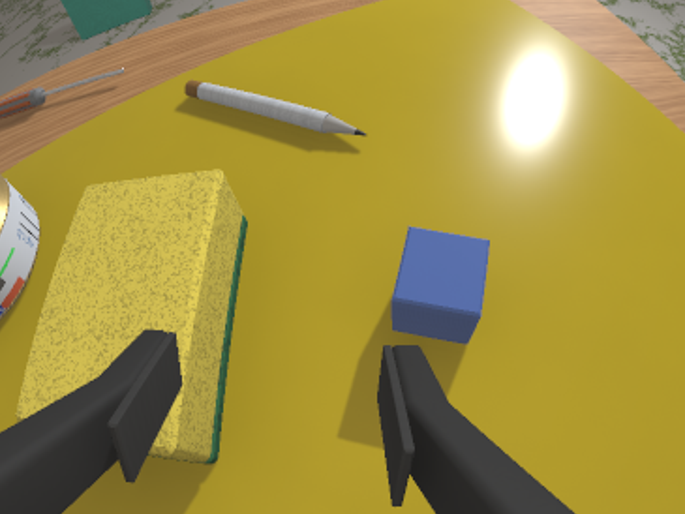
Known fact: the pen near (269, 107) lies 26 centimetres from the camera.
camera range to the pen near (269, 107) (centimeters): 26
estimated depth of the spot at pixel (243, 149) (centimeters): 25.9
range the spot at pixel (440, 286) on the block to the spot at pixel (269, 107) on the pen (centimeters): 16.6
